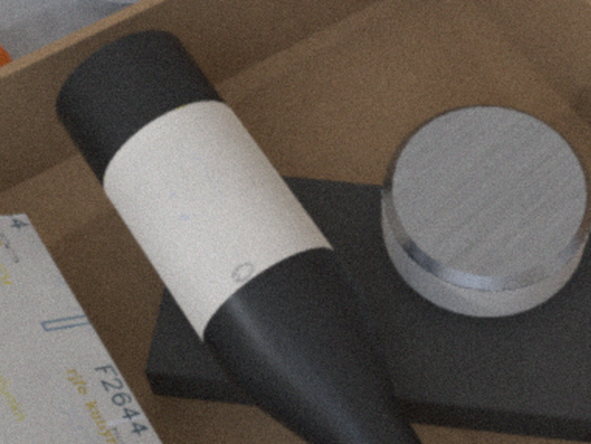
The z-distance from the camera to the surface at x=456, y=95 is 22.8 in.
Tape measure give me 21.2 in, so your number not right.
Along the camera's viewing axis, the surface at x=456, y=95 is 21.2 in out.
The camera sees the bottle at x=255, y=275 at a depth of 16 in.
